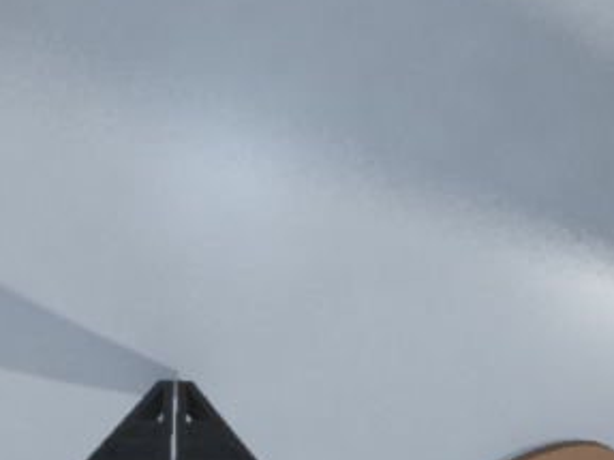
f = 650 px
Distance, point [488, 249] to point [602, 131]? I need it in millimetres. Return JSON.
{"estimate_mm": 48}

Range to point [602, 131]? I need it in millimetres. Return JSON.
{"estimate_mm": 174}

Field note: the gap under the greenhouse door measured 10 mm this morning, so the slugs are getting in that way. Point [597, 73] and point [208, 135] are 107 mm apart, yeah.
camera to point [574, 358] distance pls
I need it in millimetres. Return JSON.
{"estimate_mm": 184}

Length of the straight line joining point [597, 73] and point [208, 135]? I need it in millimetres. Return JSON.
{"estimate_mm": 107}

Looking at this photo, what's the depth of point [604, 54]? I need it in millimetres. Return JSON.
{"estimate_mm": 163}

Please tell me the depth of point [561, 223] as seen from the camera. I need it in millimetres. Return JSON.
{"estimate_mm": 171}

